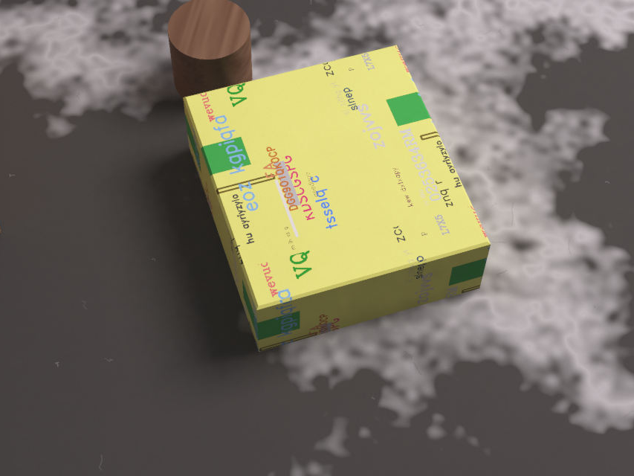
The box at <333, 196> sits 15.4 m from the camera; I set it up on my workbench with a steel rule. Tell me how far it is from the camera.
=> About 15.4 inches, going by the photo. Is 15.4 m a typo?
